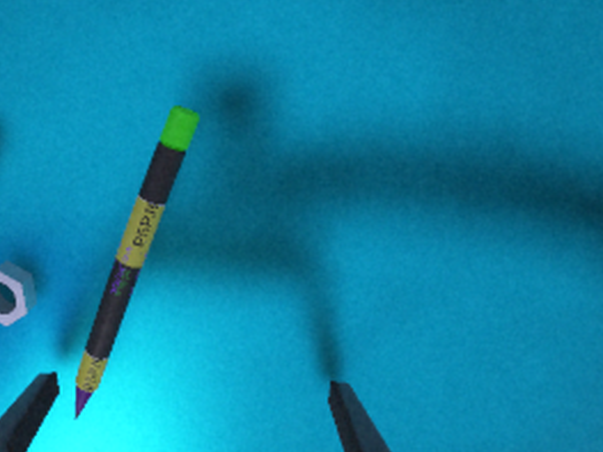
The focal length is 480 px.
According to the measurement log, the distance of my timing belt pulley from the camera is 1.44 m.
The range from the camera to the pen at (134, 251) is 0.12 m.
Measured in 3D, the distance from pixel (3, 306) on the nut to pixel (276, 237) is 0.09 m.
